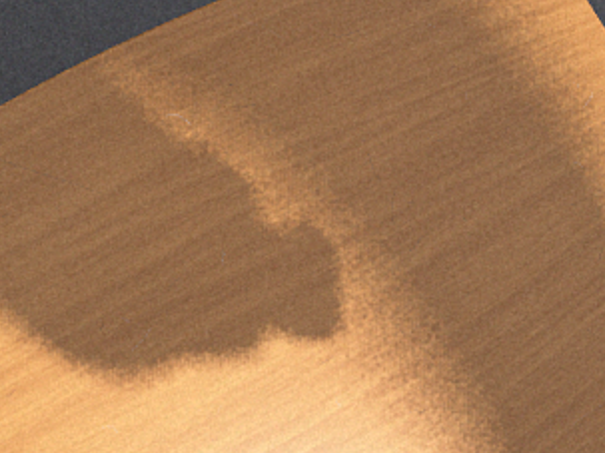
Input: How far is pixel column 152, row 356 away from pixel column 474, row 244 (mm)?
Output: It comes to 138 mm.
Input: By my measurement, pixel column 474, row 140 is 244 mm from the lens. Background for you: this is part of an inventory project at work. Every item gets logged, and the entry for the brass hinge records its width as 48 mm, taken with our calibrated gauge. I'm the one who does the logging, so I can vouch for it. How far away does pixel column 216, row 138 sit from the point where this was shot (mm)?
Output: 225 mm.
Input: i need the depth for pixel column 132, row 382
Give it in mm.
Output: It's 203 mm away.
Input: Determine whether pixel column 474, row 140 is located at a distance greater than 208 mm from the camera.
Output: Yes
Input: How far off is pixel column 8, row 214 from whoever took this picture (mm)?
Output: 206 mm.
